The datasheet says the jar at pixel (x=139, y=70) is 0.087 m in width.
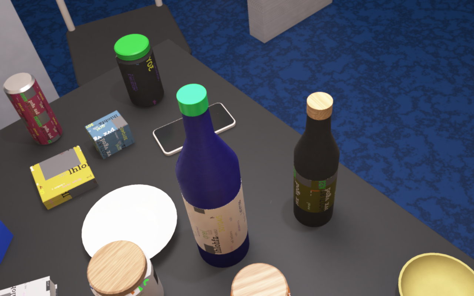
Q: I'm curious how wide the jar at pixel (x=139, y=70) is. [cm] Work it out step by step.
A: Actual span ≈ 8.7 cm (given)
So the width is 8.7 cm.
